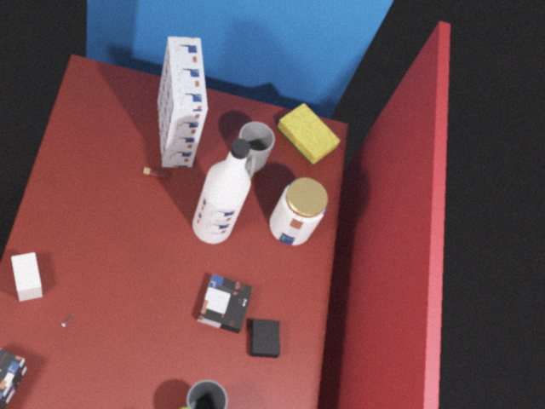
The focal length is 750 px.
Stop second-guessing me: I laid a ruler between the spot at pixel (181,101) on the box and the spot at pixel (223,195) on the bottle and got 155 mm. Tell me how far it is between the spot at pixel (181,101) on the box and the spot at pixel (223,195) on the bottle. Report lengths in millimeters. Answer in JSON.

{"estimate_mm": 155}

